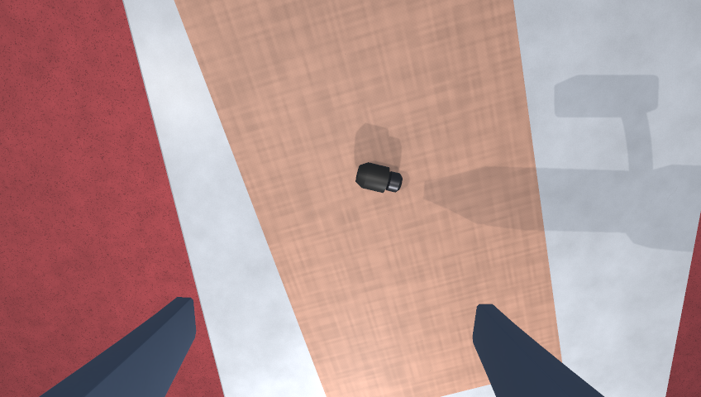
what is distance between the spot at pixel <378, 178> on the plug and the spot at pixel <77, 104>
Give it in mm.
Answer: about 1134 millimetres
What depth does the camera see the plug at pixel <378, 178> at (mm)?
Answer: about 318 millimetres
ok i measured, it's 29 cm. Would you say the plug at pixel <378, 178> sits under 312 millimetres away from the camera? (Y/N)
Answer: Y
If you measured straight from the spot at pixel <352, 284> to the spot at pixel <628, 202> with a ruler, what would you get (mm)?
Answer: about 266 millimetres
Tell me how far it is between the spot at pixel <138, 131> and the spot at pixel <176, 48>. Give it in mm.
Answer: about 835 millimetres
